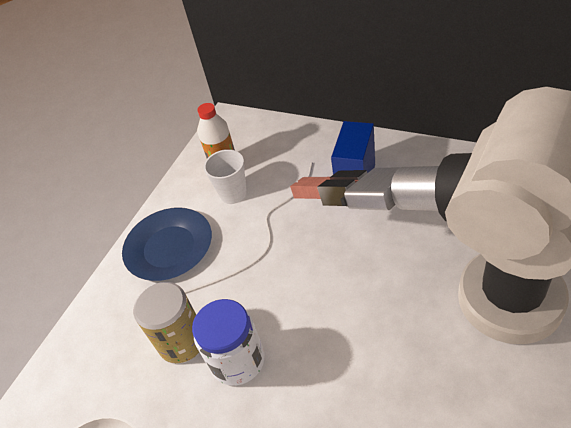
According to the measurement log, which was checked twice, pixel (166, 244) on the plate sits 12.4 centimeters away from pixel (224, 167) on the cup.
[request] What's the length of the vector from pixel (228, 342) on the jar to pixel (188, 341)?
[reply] 7.5 centimeters
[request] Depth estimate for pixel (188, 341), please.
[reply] 56.3 centimeters
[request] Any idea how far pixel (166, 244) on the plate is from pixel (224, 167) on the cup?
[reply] 12.4 centimeters
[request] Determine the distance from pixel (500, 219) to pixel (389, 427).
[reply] 22.3 centimeters
